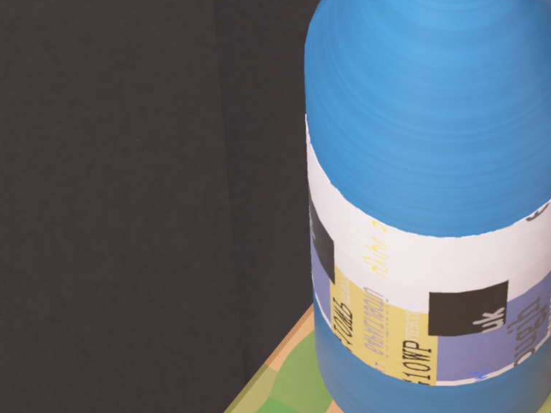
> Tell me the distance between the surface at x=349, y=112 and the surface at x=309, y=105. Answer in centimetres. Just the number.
1.9
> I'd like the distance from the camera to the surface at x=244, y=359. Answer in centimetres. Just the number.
173.9
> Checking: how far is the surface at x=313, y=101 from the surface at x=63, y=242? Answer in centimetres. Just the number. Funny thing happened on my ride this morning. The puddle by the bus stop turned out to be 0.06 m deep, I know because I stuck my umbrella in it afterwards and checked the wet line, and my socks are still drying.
68.6
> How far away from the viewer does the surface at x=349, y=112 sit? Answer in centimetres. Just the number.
70.5
